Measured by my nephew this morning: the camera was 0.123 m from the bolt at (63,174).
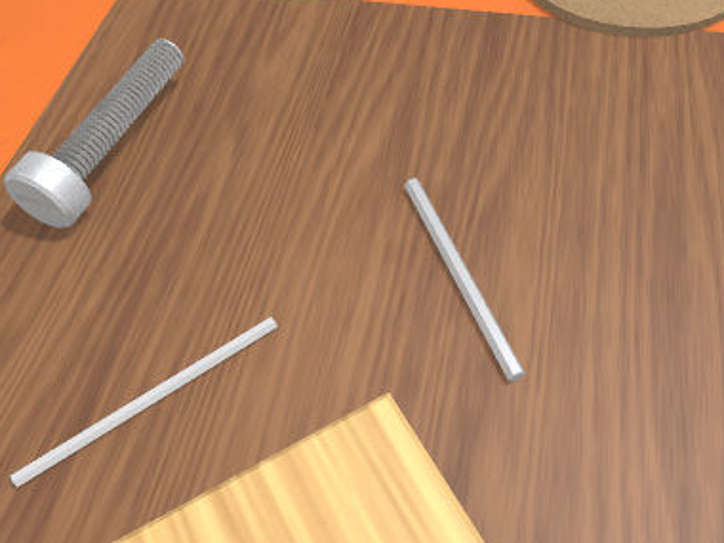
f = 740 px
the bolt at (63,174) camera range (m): 0.123
